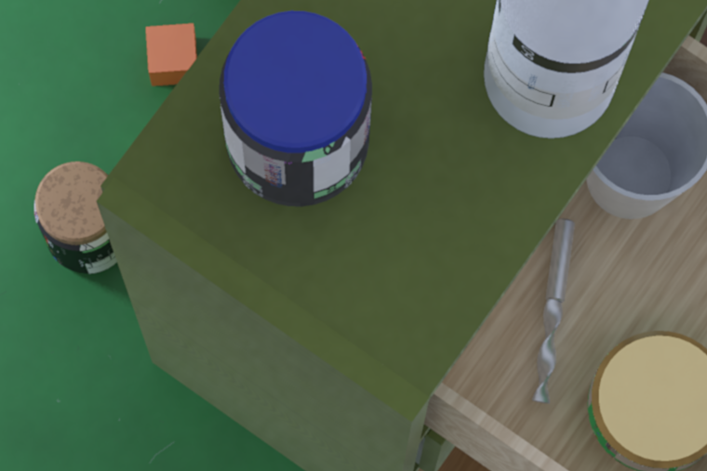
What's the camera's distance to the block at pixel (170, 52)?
That's 206 cm.
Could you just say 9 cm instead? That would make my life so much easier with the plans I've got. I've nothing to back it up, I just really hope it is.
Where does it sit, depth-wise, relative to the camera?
It's about 206 cm away.
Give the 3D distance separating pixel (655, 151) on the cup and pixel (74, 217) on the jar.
Somewhere around 46 cm.
